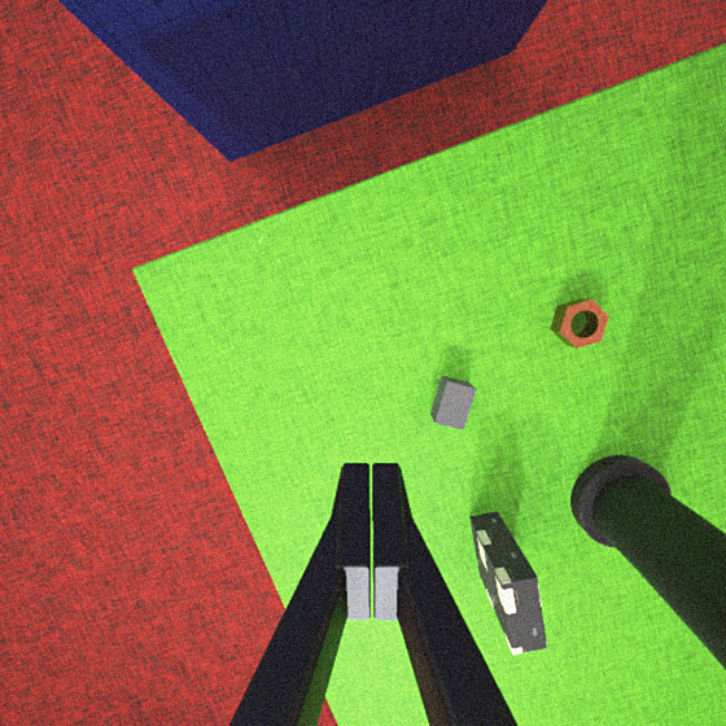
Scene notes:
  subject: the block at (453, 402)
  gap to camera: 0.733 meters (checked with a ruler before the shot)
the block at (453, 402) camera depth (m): 0.733
